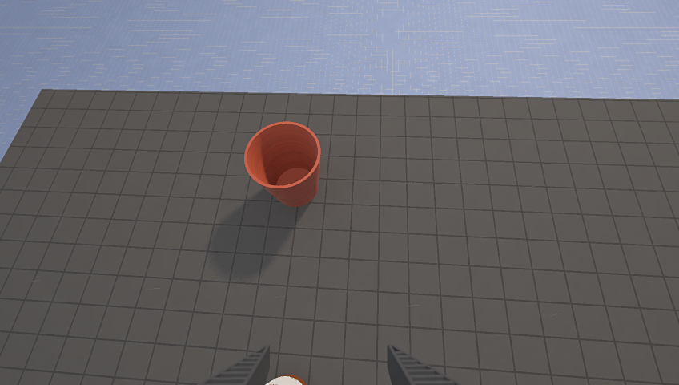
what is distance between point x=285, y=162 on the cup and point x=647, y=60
1704 mm

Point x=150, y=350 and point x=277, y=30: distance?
1489 mm

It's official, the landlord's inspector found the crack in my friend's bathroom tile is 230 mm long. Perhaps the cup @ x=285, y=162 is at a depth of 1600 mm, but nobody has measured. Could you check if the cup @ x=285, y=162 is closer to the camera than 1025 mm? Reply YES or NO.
YES

